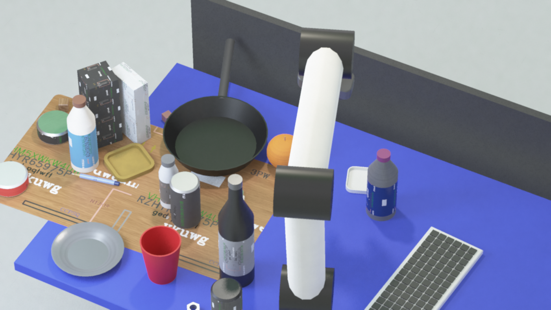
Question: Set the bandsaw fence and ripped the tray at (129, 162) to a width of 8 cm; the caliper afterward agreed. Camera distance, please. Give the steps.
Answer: Actual size = 8.0 cm, as given
Edges: (109, 170), (149, 154)
Apparent size = sqrt((149 - 109)^2 + (170 - 154)^2) = 43 px
Focal length: about 2130 px
Depth = focal length * actual size / apparent size = 2130 * 8.0 / 43 = 396.3 cm
